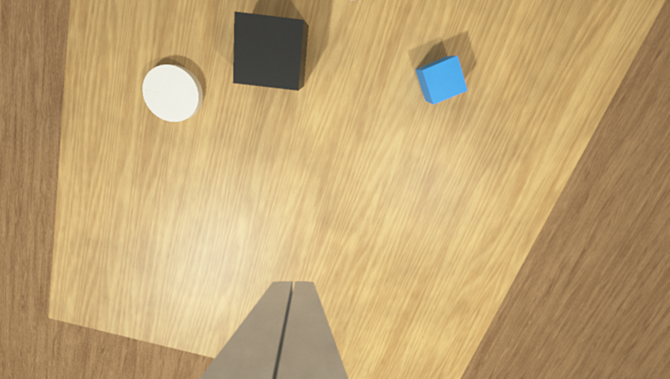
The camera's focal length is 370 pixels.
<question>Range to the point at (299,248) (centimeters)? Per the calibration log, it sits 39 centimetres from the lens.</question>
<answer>39</answer>
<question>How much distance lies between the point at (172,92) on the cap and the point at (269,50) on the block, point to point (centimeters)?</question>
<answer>10.7</answer>
